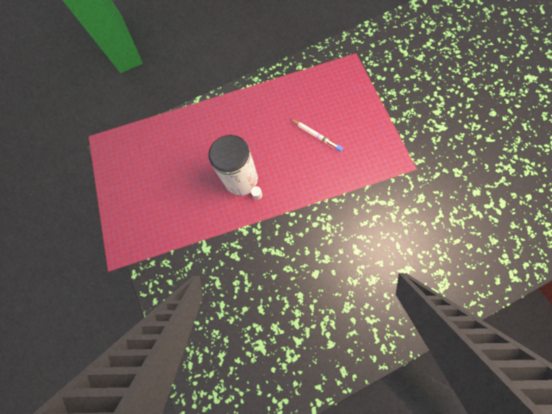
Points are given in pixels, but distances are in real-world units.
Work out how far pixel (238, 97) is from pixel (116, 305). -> about 123 cm
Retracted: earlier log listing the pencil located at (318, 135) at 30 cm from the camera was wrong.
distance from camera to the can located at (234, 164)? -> about 42 cm
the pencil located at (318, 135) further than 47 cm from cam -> yes
